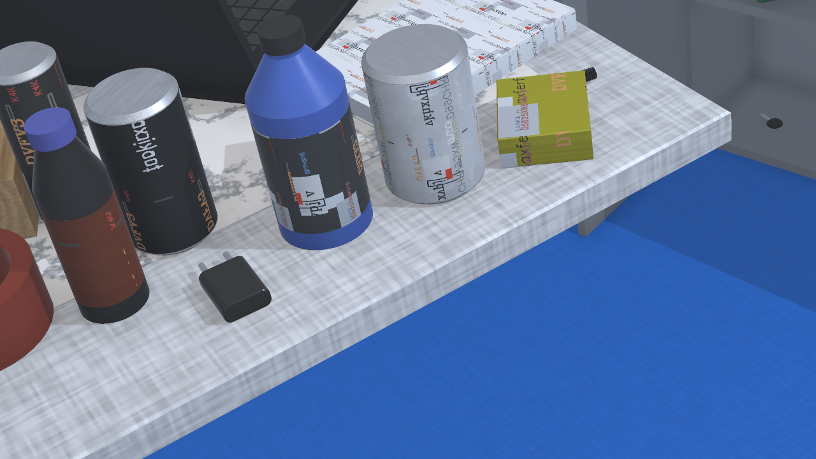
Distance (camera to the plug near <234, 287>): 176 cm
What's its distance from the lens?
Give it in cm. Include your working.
Distance from the camera = 176.0 cm, as given
No estimate is needed, so the answer is 176.0 cm.
